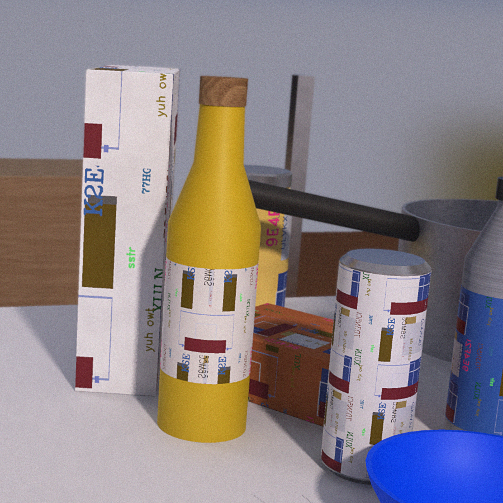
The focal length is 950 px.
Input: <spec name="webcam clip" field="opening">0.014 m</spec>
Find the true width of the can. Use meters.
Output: I'd say 0.052 m.
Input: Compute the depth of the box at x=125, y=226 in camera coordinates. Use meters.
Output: Roughly 0.662 m from the viewpoint.
